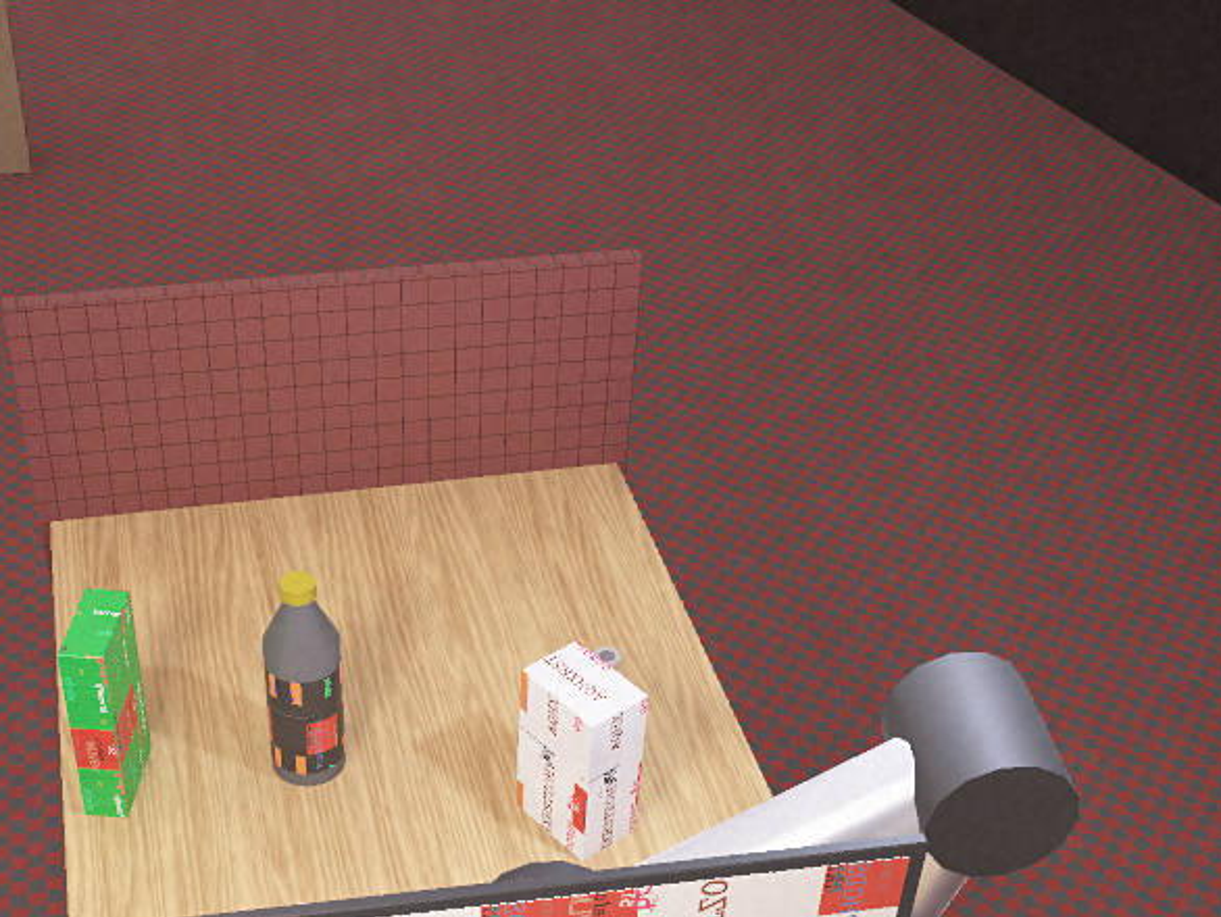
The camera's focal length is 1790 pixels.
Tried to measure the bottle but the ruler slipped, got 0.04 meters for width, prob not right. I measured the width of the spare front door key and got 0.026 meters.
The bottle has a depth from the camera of 1.5 meters.
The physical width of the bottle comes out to 0.06 meters.
